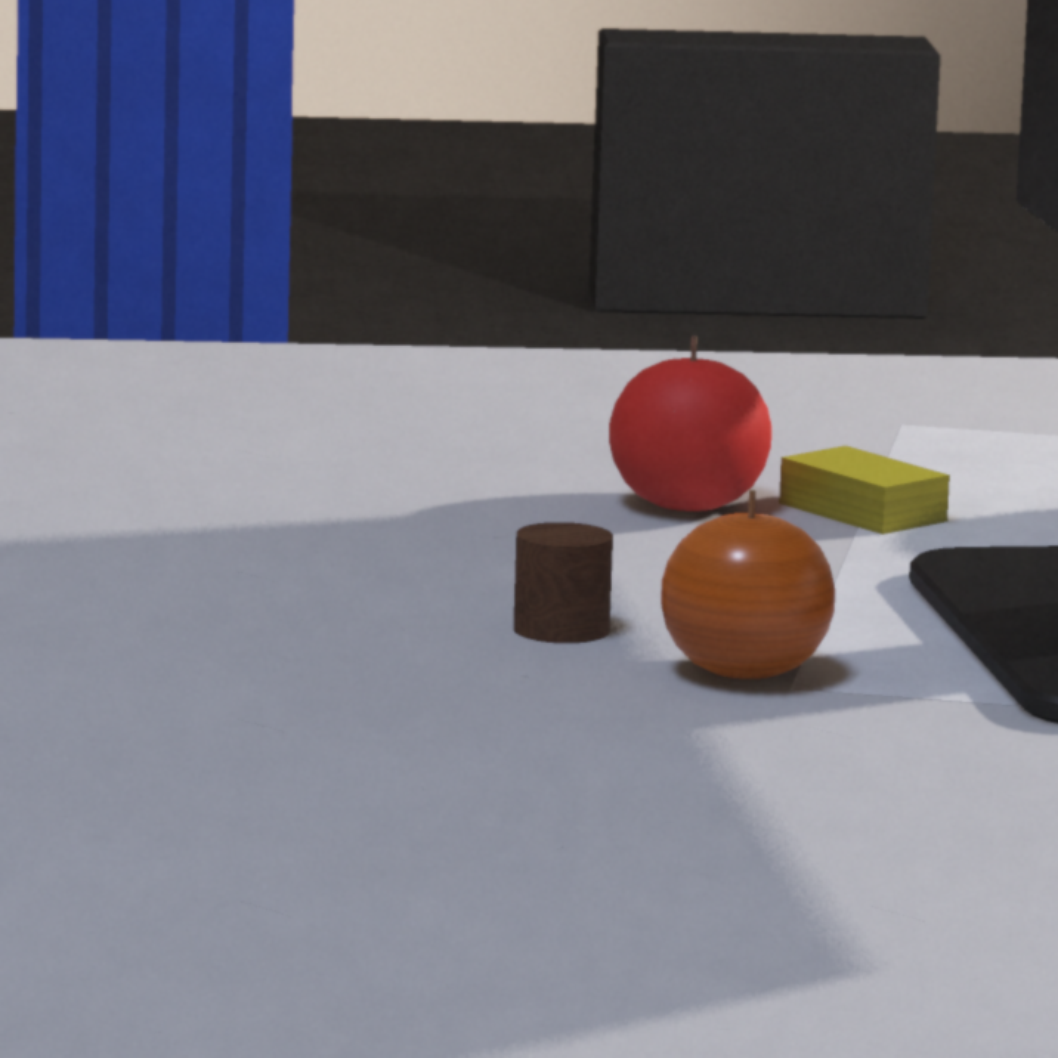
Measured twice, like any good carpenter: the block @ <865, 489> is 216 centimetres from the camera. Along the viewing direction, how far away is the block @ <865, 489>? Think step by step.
Depth = 216.0 cm (from the question)
No estimate is needed, so the answer is 216.0 cm.
